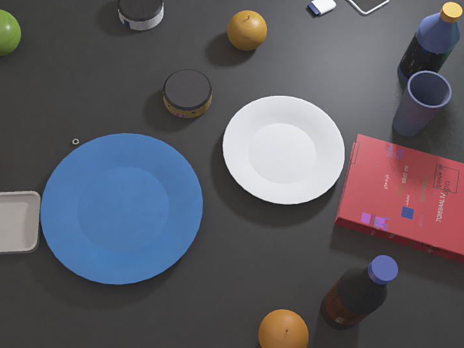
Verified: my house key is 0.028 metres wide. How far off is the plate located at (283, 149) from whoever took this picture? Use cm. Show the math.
Real size ~ 20.1 cm
Edge pixels: (223, 150), (344, 150)
Size in pixels = 344 - 223 = 121 px
Focal length ~ 590 px
Distance from the camera = focal length * real size / size in pixels = 590 * 20.1 / 121 = 98.0 cm
